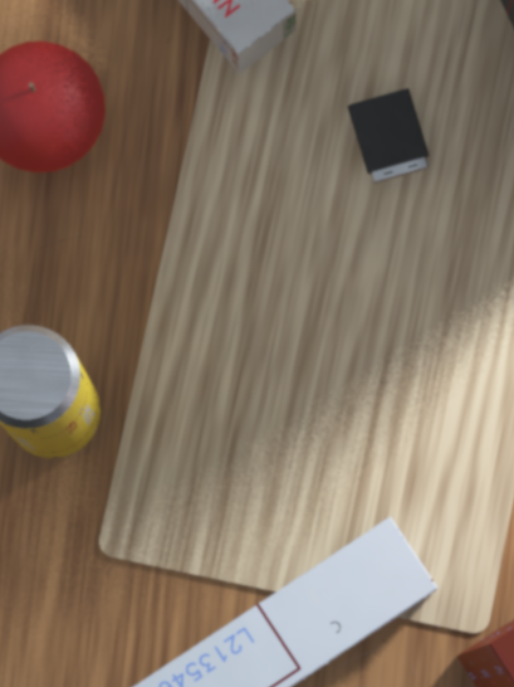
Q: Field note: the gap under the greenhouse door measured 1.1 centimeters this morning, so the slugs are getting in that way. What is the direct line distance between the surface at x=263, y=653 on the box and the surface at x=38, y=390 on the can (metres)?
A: 0.196
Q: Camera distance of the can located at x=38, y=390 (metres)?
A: 1.106
